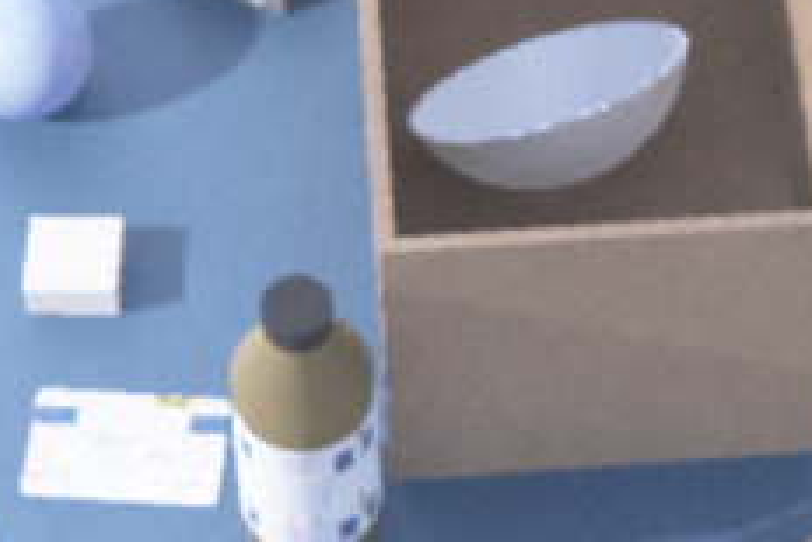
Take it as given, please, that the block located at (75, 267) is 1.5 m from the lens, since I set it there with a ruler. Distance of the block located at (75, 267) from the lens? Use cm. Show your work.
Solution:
Distance ≈ 150.0 cm (given)
No estimate is needed, so the answer is 150.0 cm.
